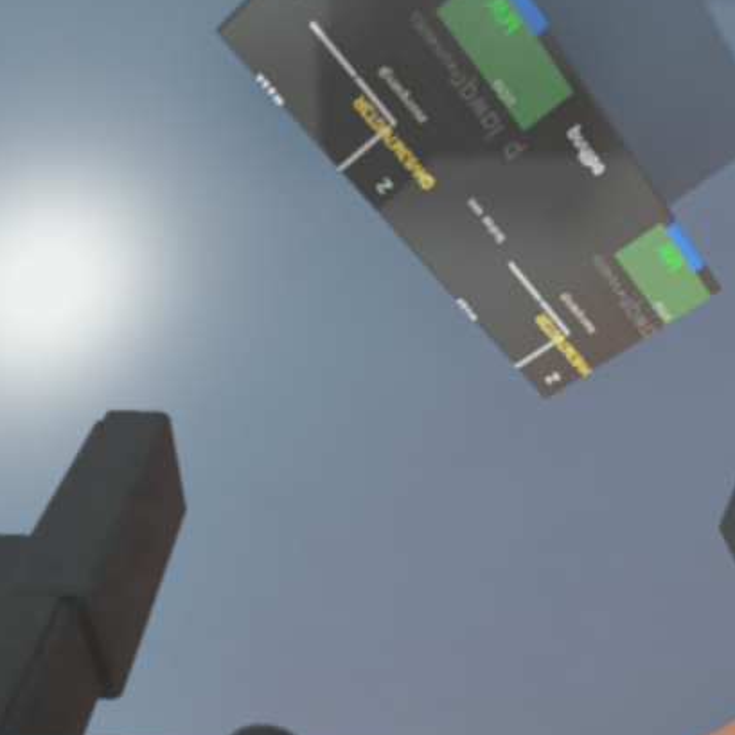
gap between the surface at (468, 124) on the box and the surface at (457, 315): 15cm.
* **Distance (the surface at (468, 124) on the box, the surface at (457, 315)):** 15cm
